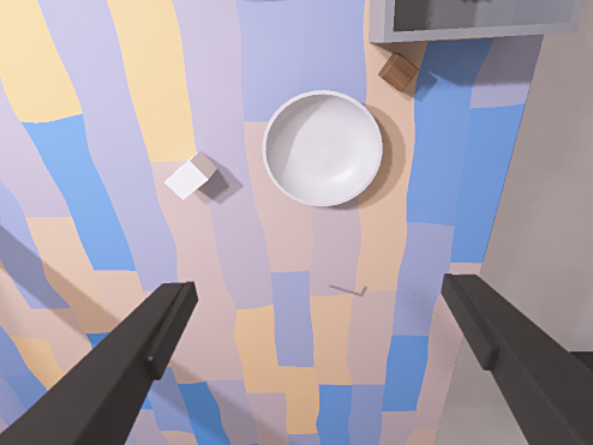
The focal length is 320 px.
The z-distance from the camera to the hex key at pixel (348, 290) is 38.8 cm.
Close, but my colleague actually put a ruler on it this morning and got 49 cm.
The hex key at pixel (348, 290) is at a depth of 49 cm.
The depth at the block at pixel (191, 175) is 37.1 cm.
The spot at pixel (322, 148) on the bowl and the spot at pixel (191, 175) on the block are 15.5 cm apart.
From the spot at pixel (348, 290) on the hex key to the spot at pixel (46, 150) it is 44 cm.
